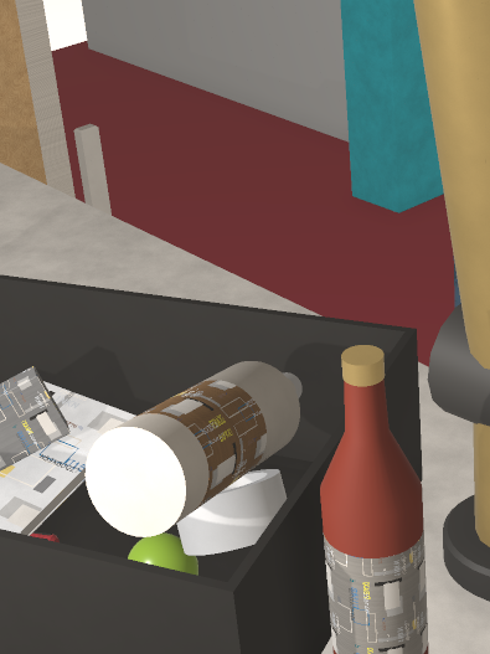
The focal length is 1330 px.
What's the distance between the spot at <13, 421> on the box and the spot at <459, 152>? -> Around 55.1 centimetres, point to point.
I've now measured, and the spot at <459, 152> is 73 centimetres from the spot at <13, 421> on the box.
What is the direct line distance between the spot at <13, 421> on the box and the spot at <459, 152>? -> It comes to 73 centimetres.
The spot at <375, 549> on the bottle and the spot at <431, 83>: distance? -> I get 44.9 centimetres.
